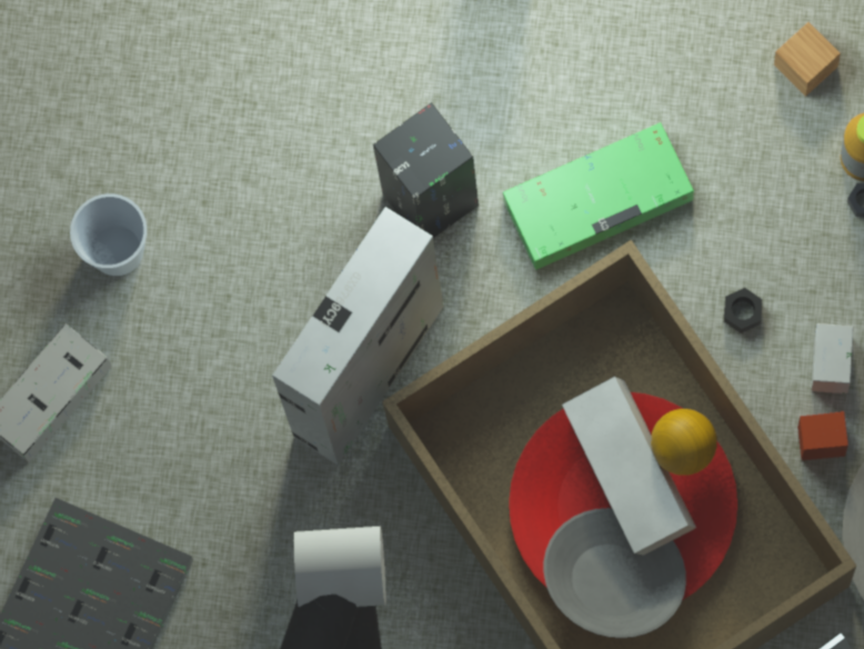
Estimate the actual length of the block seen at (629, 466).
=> 0.6 feet or so.
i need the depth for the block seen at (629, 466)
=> It's roughly 13.7 feet from the lens.
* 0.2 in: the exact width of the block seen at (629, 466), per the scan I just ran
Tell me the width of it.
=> About 0.2 feet, going by the photo. Is 0.2 in a typo?
